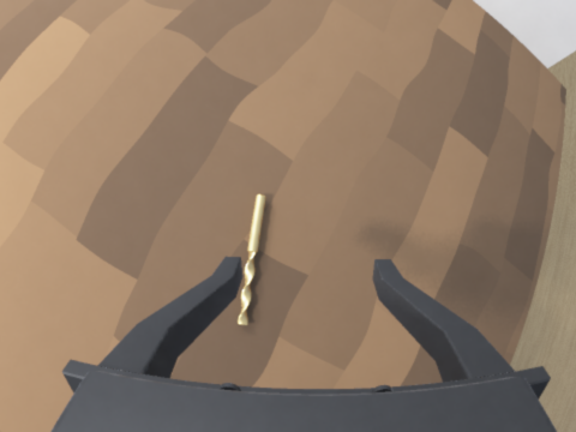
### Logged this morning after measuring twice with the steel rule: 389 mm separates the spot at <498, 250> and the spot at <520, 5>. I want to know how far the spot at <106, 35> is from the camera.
222 mm

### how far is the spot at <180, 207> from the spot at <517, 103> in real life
347 mm

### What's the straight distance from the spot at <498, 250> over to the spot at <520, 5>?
389 mm

